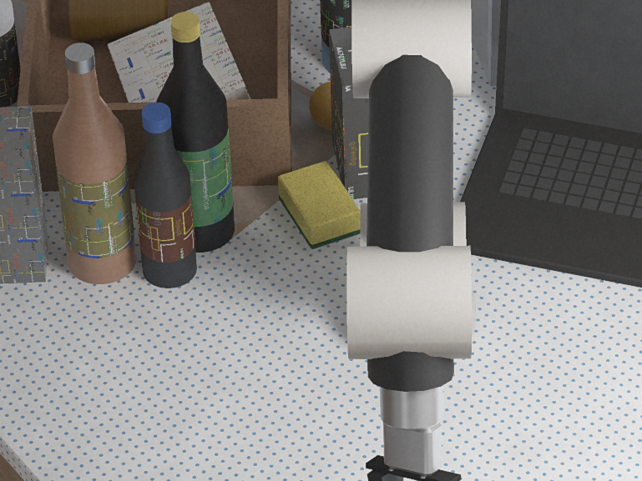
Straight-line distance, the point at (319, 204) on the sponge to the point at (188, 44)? 0.3 m.
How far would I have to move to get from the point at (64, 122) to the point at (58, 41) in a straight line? 0.4 m.
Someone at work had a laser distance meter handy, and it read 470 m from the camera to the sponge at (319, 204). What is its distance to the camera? It looks closer to 3.3 m, so I'd double-check that 470 m.
